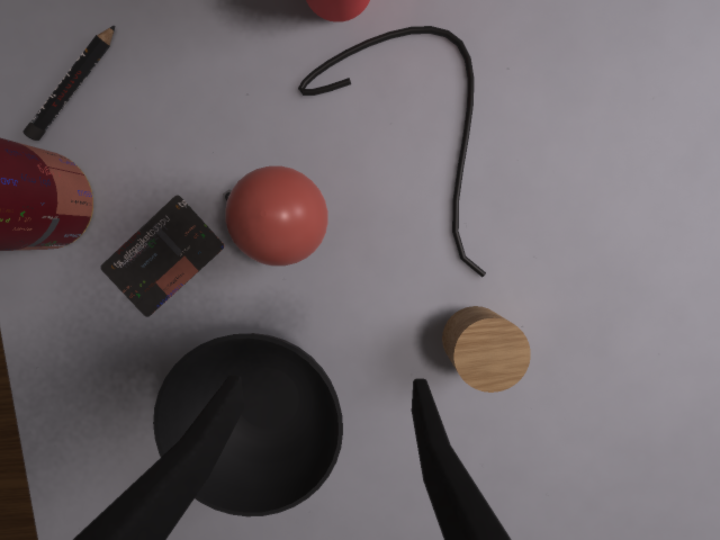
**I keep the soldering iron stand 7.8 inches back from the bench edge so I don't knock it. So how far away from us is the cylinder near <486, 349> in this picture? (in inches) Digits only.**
9.4

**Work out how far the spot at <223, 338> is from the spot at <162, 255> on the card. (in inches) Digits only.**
3.8

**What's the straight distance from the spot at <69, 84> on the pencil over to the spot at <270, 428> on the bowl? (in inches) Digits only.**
11.7

